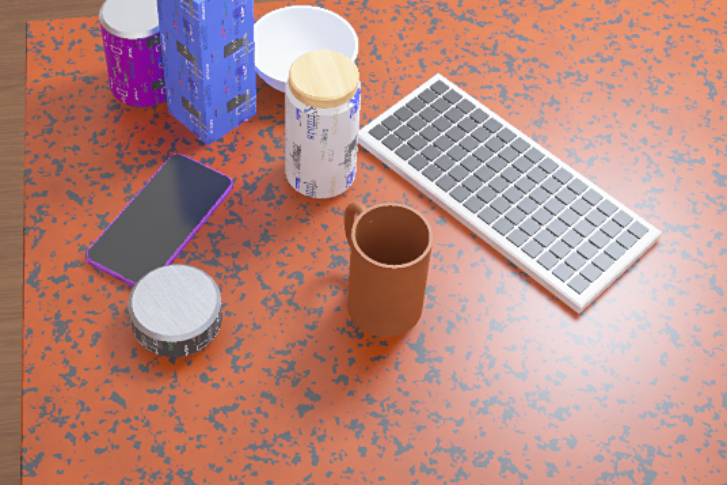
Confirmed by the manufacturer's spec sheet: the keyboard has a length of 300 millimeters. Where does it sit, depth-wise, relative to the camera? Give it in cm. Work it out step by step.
Physical span: about 30.0 cm, as given
Edge pixels: (399, 102), (621, 274)
Span in the image = sqrt((621 - 399)^2 + (274 - 102)^2) = 281 px
Focal length: about 1240 px
Distance from the camera = focal length * physical span / span in the image = 1240 * 30.0 / 281 = 132.4 cm
